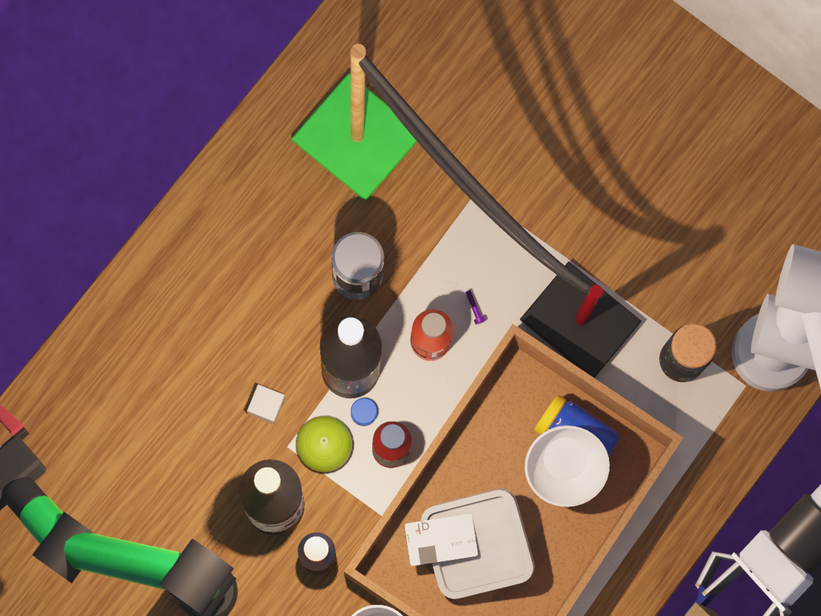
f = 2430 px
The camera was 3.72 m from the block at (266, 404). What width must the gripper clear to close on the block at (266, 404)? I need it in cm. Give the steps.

Distance ≈ 372.0 cm (given)
Opposite edges: (251, 398), (281, 410)
Size in the image = √((281 − 251)² + (410 − 398)²) = 32 px
Physical size = distance × size in the image ÷ focal length = 372.0 × 32 ÷ 2430 = 4.9 cm
